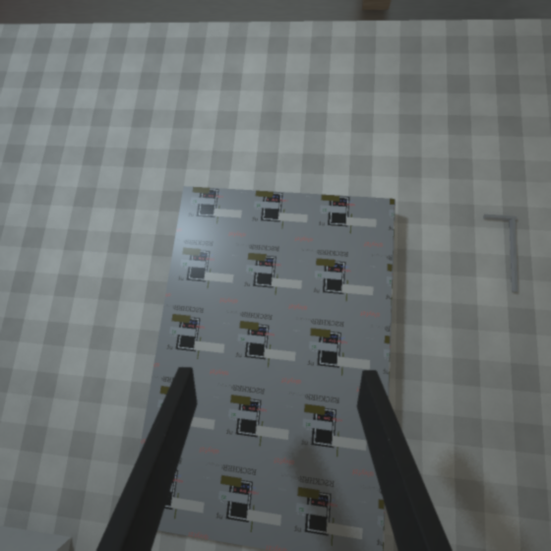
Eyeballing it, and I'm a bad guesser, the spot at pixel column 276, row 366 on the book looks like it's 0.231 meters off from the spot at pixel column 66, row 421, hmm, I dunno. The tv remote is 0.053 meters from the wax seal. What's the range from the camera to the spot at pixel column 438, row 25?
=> 0.284 meters
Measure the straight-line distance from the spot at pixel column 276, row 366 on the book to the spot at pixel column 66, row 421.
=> 0.18 meters
